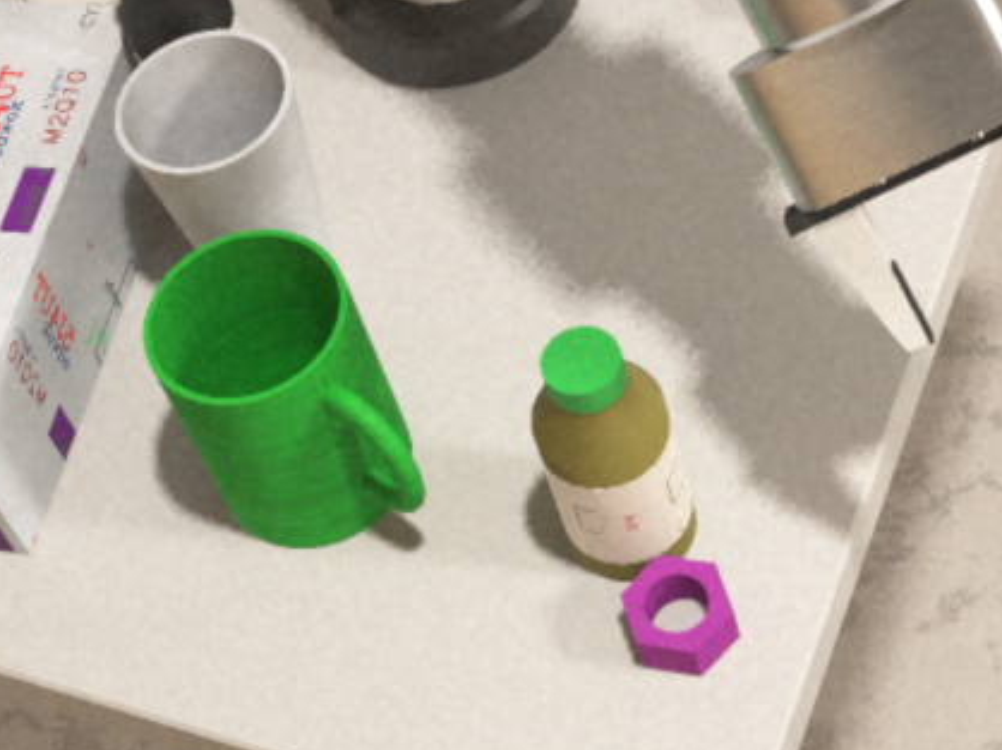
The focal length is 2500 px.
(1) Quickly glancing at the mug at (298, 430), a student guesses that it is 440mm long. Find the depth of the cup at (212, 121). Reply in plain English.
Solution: The cup at (212, 121) is at a depth of 1101mm.
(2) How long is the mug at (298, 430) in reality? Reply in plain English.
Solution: The overall length of the mug at (298, 430) works out to 133mm.
